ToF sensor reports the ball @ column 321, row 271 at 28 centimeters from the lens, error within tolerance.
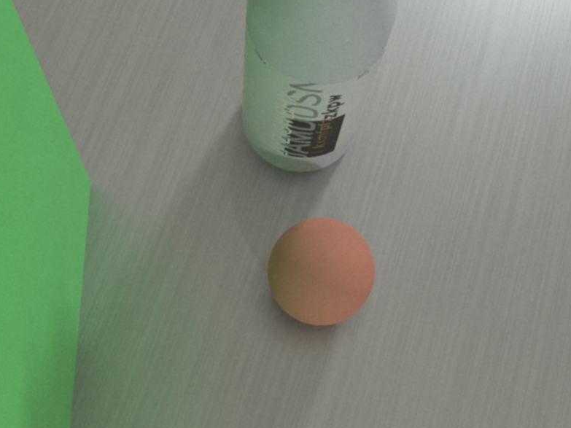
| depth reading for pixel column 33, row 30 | 34.6 centimeters |
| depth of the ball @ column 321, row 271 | 28 centimeters |
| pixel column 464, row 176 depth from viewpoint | 33.8 centimeters |
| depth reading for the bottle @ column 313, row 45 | 24.6 centimeters |
